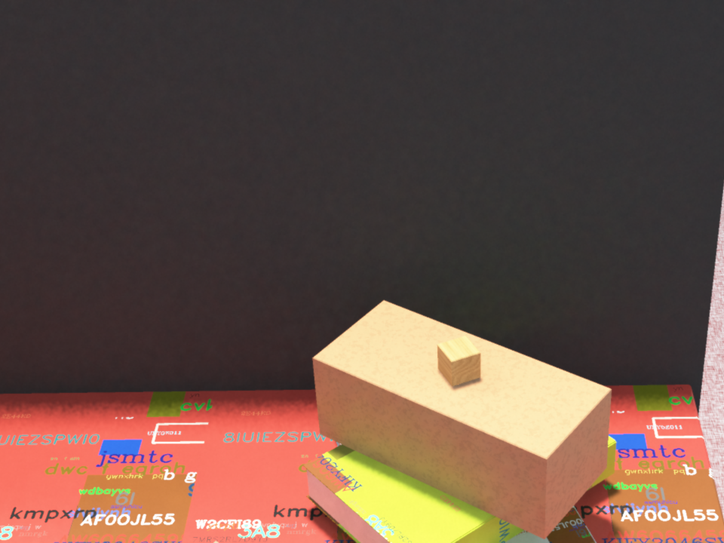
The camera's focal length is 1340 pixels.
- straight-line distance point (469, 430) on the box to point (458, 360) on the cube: 0.057 meters
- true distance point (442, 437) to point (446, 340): 0.096 meters
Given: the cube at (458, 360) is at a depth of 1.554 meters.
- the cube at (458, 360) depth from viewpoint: 1.554 meters
